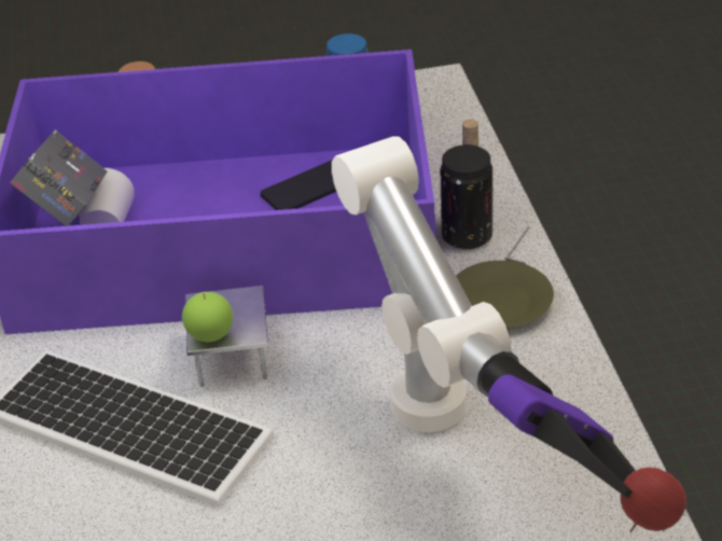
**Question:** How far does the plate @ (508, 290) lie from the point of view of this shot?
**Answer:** approximately 1.91 meters

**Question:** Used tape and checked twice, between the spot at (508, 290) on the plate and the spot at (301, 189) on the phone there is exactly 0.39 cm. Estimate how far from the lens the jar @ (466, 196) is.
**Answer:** approximately 1.93 meters

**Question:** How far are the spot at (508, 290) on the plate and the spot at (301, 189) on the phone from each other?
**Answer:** That 0.39 cm doesn't fit this picture. I'd estimate 0.39 meters.

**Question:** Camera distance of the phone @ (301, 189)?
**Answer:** approximately 2.12 meters

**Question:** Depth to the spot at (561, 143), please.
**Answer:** approximately 3.5 meters

